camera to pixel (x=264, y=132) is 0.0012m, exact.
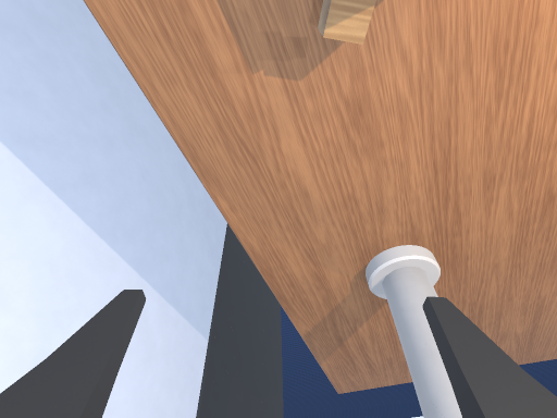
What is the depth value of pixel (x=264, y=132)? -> About 0.289m, going by the photo. Is 0.0012m a typo?
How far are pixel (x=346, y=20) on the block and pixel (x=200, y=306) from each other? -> Approximately 0.875m.
